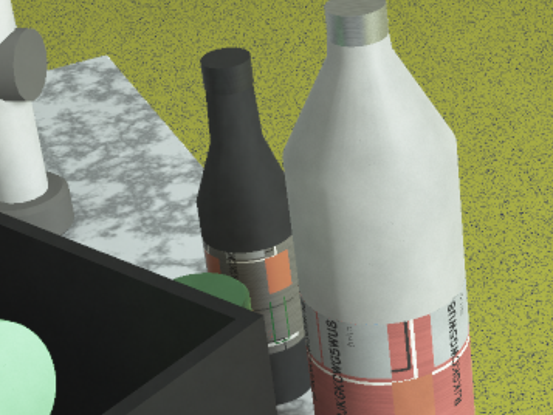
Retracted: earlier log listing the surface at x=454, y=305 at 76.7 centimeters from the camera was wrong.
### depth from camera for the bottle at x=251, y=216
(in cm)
Around 92.6 centimeters

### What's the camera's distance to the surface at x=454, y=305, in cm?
Around 79.8 centimeters

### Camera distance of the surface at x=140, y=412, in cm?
Around 71.7 centimeters

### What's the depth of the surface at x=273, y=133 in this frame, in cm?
Around 304.4 centimeters

